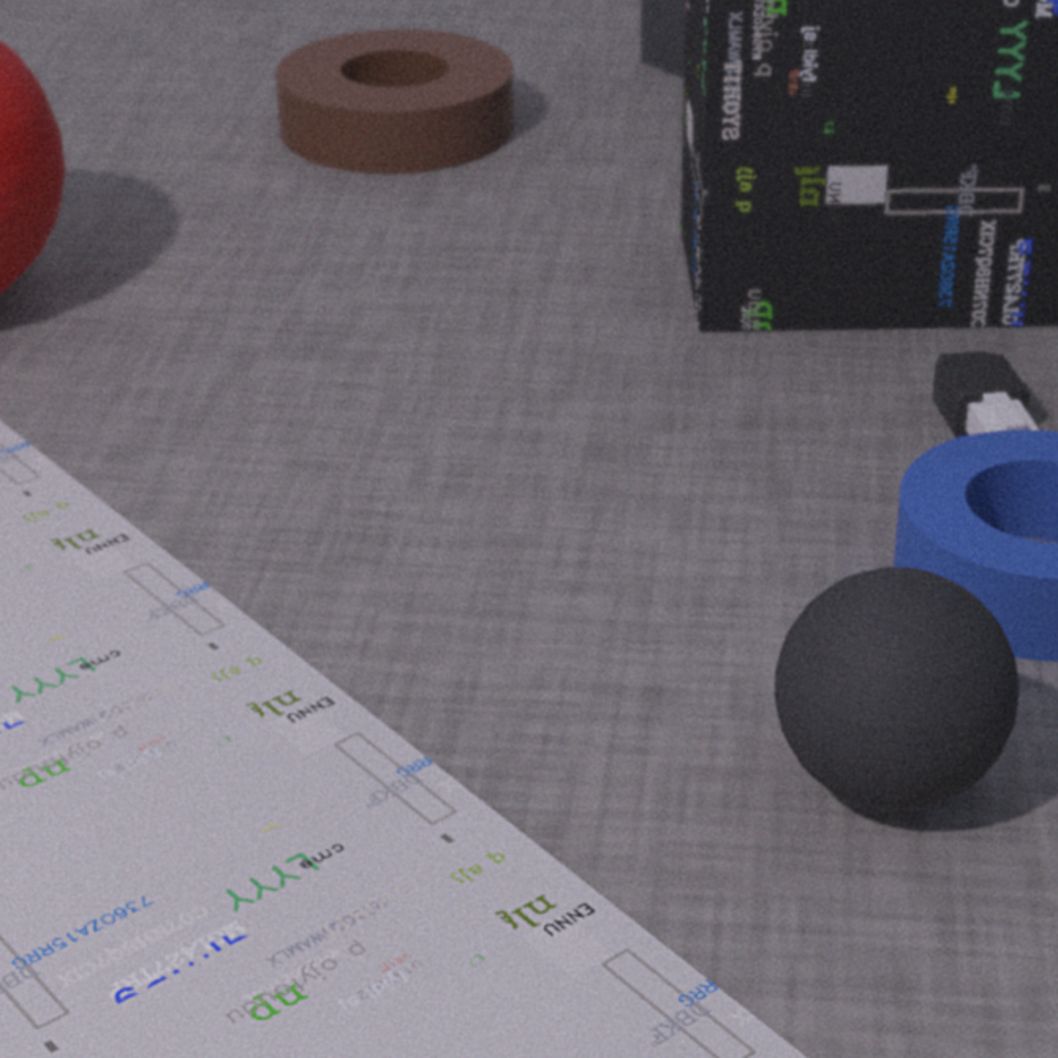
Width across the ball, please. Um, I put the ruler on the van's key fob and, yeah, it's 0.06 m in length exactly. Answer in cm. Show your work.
Depth ≈ 37.0 cm
Endpoints: (810, 602), (983, 775)
Span in the image = sqrt((983 - 810)^2 + (775 - 602)^2) = 245 px
Focal length ≈ 2190 px
True span = depth * span in the image / focal length = 37.0 * 245 / 2190 = 4.1 cm
